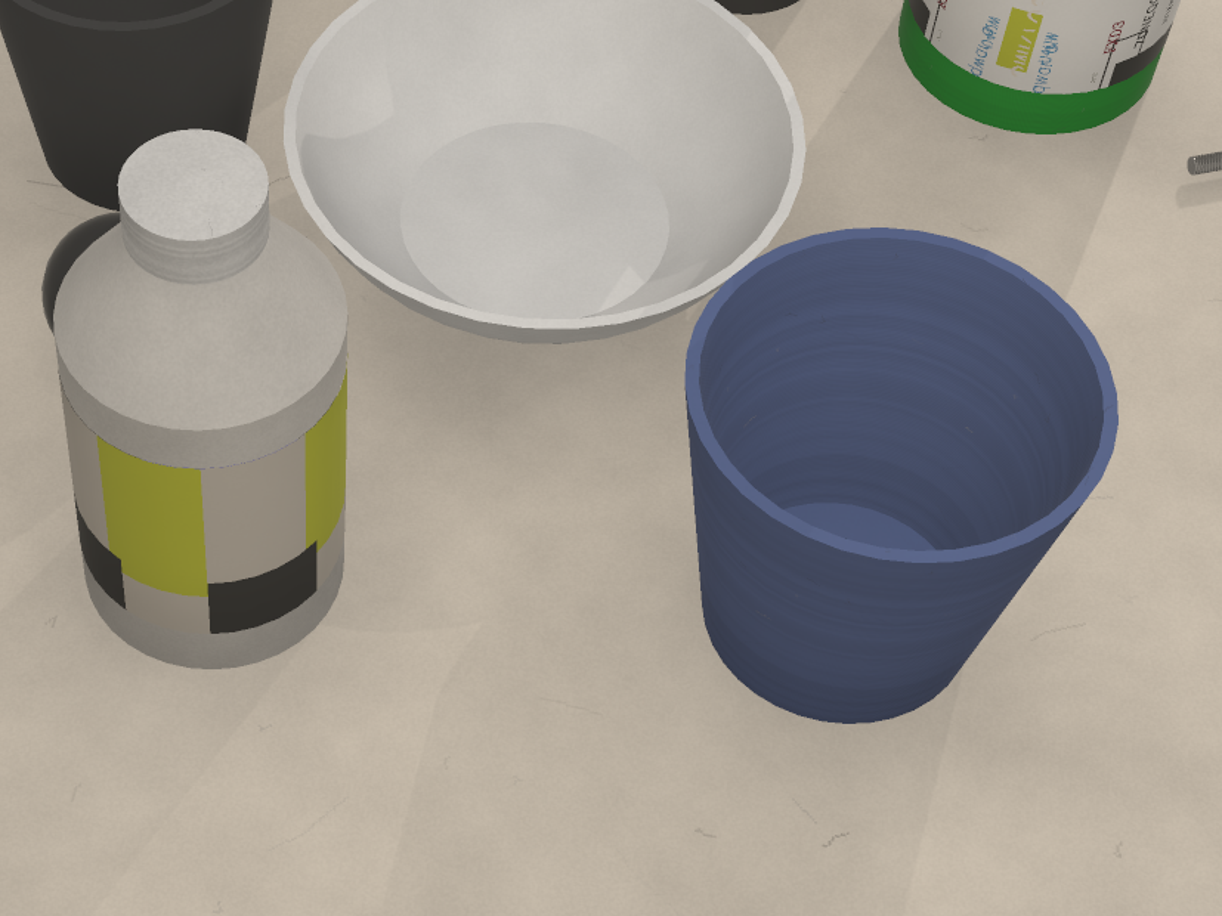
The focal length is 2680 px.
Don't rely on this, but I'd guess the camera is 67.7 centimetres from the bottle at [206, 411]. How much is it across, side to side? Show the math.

Distance ≈ 56.5 cm
Endpoints: (62, 398), (346, 398)
Apparent span = 346 − 62 = 284 px
Physical span = distance × apparent span ÷ focal length = 56.5 × 284 ÷ 2680 = 6.0 cm
